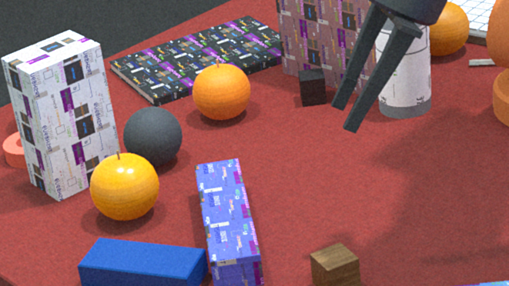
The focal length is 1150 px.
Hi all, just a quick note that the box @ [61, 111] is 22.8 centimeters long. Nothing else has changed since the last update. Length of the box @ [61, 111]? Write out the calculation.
Actual size = 22.8 cm (given)
So the length is 22.8 cm.
